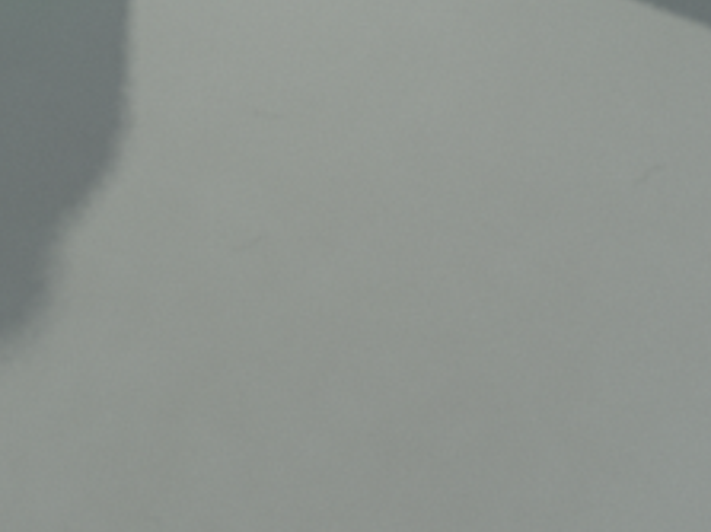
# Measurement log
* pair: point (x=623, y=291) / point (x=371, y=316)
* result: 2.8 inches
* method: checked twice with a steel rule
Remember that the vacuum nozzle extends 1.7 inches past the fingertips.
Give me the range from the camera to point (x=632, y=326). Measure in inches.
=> 12.1 inches.
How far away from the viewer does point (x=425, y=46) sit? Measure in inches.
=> 14.4 inches.
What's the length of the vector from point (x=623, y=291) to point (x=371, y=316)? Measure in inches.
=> 2.8 inches.
